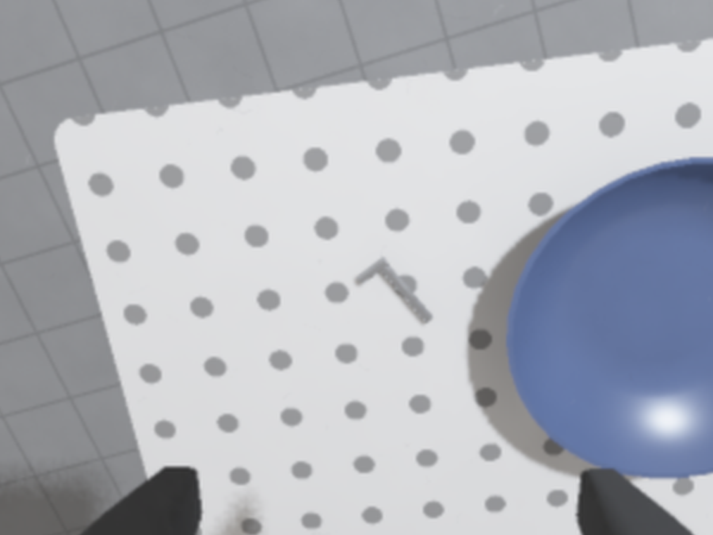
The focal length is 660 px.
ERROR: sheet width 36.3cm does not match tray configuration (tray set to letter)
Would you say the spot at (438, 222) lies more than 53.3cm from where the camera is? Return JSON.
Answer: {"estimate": false}
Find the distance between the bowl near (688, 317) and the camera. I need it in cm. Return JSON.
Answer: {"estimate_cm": 35.4}
